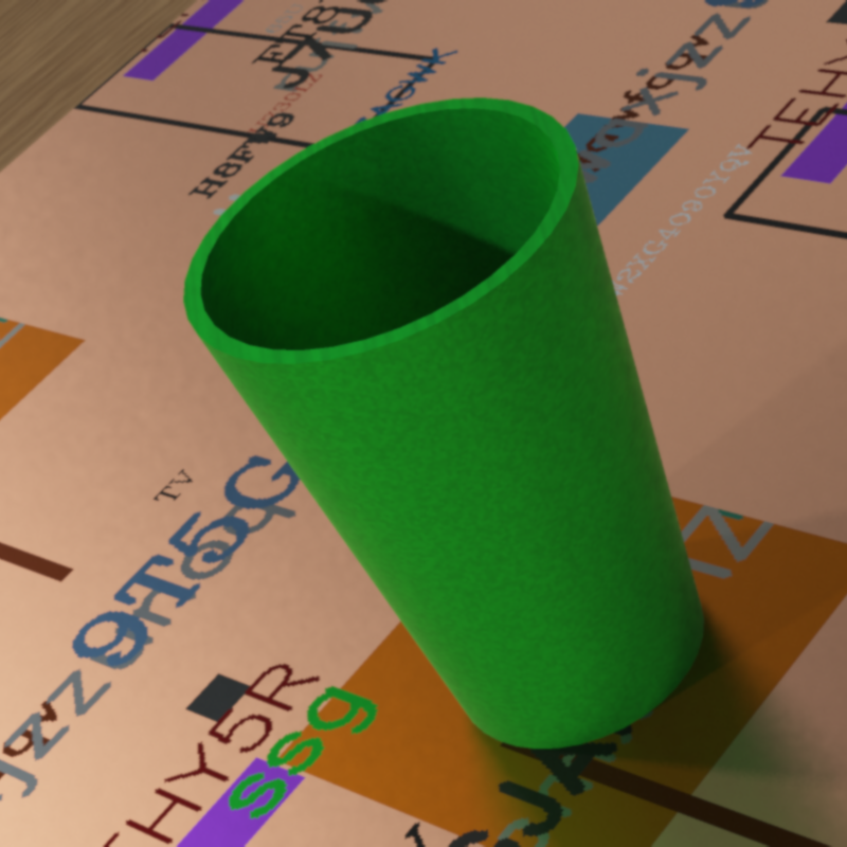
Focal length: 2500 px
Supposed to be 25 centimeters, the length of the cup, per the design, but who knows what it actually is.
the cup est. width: 6 centimeters
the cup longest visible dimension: 11 centimeters
